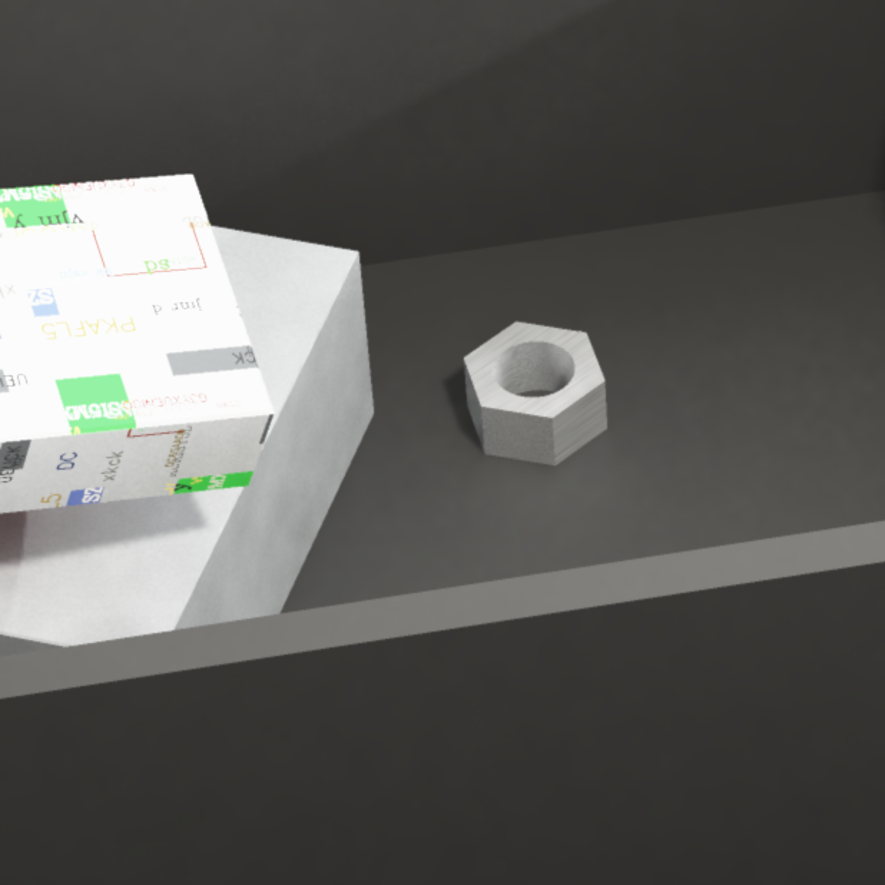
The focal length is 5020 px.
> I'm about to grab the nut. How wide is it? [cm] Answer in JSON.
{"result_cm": 3}
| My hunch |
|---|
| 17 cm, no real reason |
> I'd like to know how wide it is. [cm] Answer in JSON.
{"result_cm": 3}
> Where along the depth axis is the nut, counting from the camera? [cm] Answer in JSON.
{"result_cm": 128}
